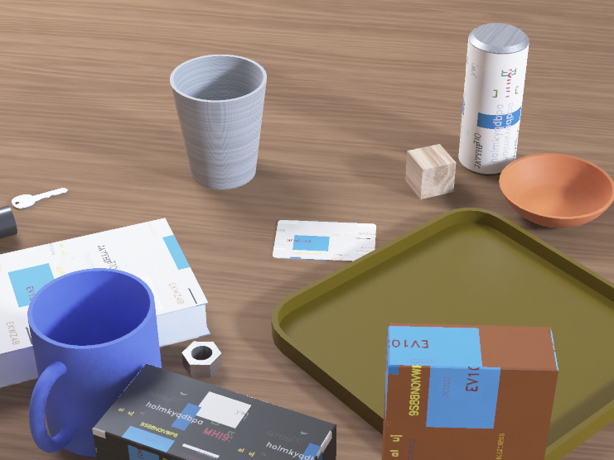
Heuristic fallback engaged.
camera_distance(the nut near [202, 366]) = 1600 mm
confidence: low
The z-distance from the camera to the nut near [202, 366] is 912 mm.
